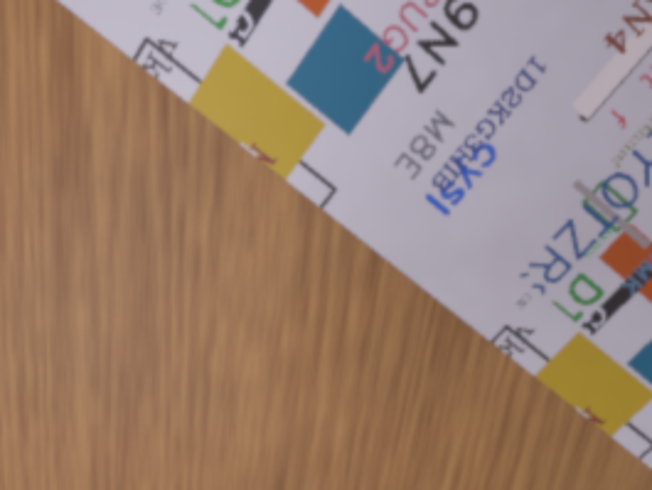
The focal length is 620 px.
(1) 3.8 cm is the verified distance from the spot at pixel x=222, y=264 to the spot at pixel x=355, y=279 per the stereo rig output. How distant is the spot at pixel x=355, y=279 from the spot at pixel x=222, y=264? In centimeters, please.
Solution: 3.8 cm
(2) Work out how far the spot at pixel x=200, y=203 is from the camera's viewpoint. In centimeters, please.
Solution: 17.5 cm
